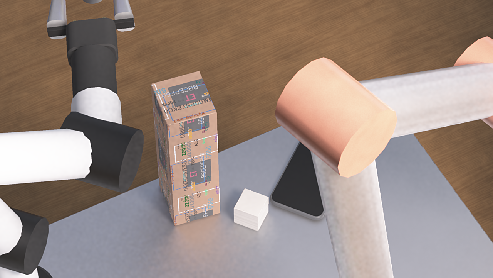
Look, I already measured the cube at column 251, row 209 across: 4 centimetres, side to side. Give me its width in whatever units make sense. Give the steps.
Real span ≈ 4.0 cm, as given
So the width is 4.0 cm.
